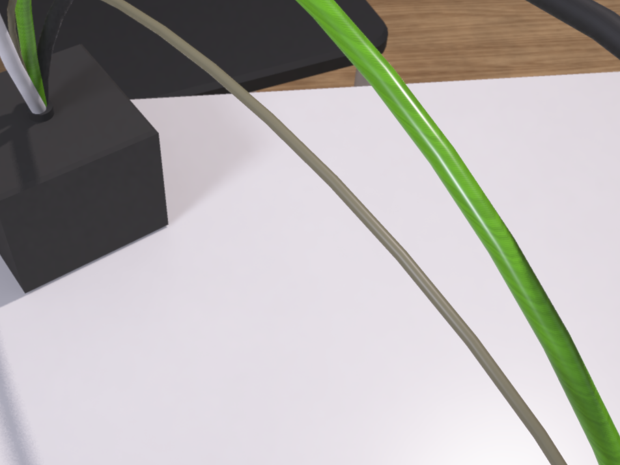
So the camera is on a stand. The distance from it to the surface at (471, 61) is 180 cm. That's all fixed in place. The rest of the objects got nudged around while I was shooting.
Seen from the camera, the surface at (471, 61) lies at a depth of 180 cm.
